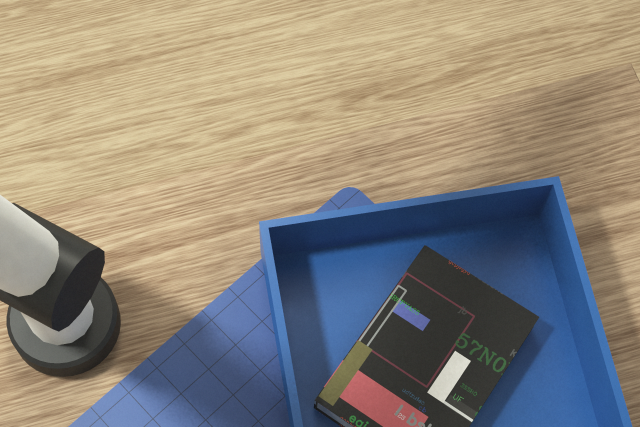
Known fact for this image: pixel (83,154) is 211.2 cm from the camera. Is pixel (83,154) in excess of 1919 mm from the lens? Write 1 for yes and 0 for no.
1
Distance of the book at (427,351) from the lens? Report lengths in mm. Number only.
1107
